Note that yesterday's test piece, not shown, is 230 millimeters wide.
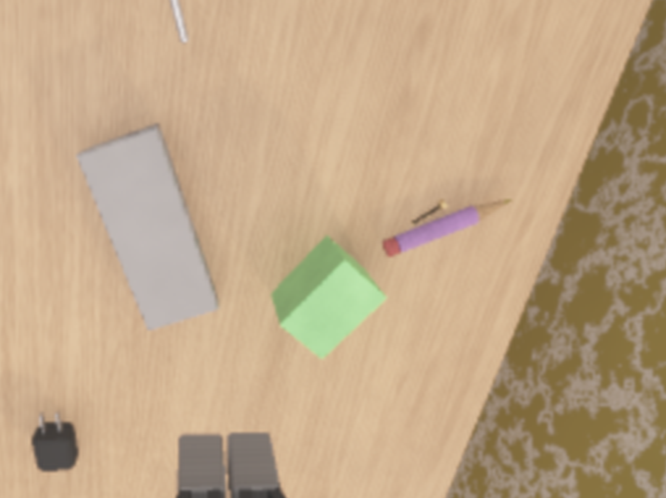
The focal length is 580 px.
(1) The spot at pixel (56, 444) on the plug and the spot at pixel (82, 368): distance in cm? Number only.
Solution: 6.1
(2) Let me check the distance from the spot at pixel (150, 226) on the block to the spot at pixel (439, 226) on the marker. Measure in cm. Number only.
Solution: 19
